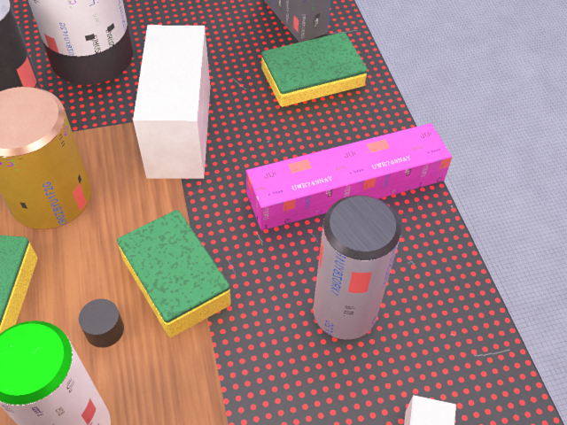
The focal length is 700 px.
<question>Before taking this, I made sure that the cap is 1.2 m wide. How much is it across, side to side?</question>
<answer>1.2 m can't be right. It looks like about 1.2in.</answer>
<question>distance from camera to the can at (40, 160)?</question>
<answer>I'd say 21.6in.</answer>
